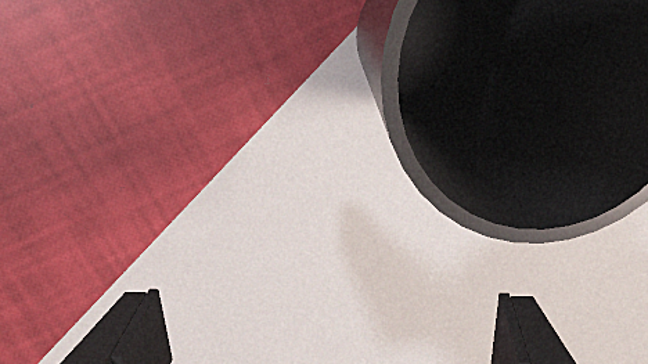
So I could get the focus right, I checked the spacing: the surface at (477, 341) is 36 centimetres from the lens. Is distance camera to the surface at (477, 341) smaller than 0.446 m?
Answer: yes
